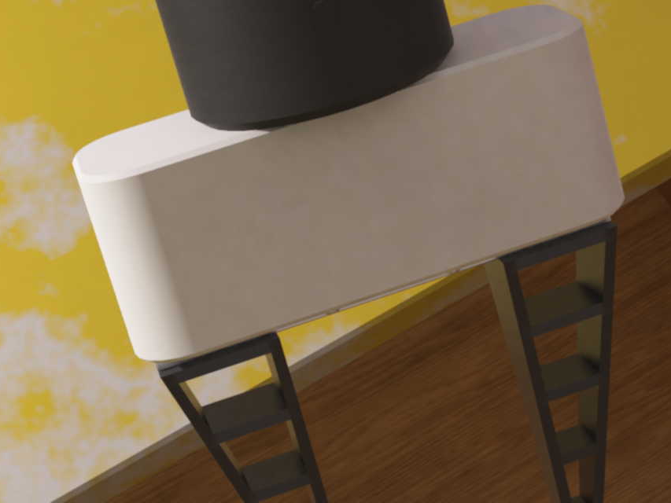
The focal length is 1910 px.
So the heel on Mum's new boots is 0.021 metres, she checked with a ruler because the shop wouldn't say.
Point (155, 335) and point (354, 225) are 0.059 metres apart.
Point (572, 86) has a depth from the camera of 0.497 metres.
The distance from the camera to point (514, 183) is 0.5 metres.
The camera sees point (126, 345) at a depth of 0.764 metres.
